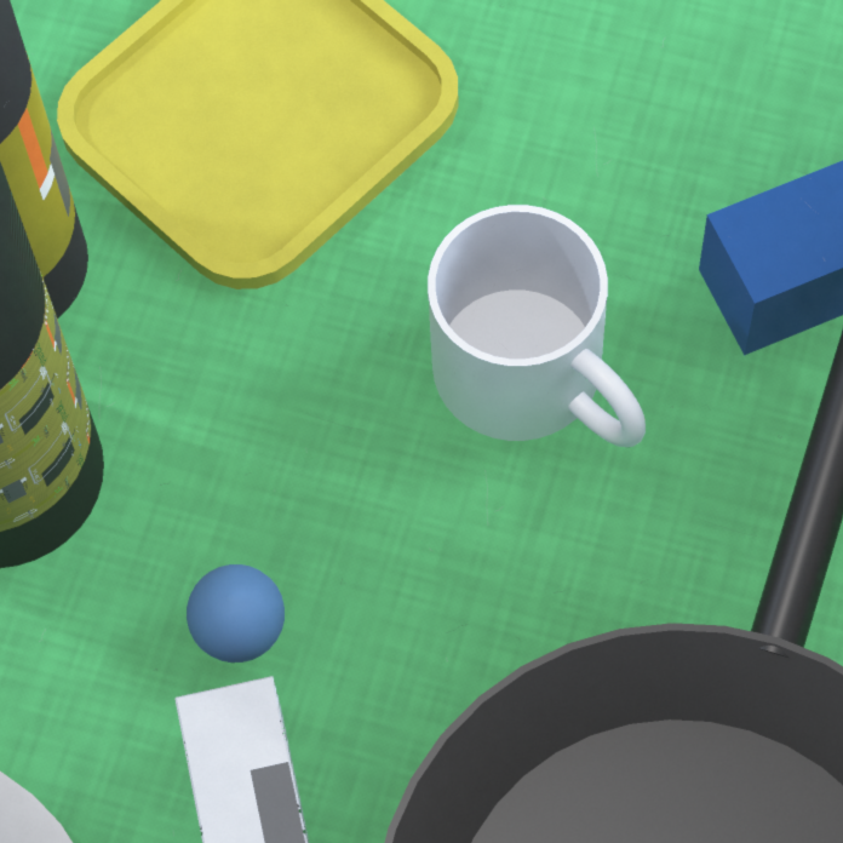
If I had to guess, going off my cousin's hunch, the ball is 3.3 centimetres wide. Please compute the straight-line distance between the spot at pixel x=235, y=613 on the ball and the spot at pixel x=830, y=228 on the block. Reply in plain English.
About 29.4 centimetres.

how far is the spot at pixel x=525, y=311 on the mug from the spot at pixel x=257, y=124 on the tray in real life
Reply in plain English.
Somewhere around 15.2 centimetres.

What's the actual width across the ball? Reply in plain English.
3.9 centimetres wide.

